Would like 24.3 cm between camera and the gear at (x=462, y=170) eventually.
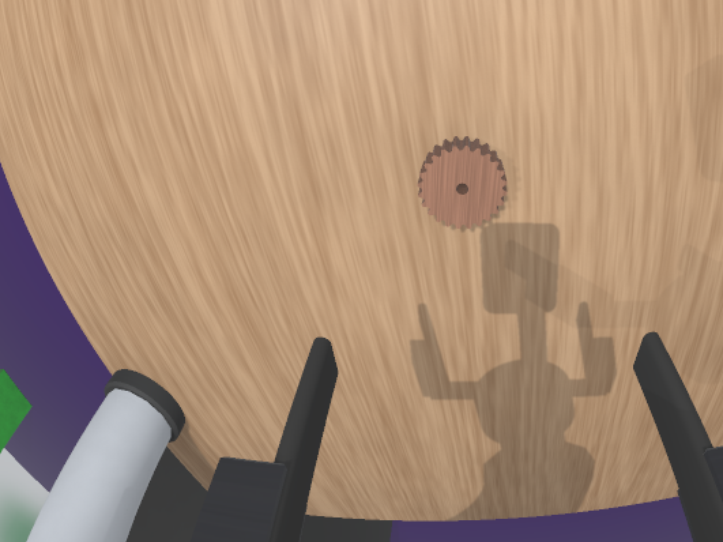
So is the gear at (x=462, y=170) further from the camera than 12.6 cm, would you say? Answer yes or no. Yes.
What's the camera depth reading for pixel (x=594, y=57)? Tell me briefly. Maybe 16.4 cm.
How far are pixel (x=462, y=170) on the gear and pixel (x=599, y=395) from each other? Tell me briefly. About 20.6 cm, straight-line.
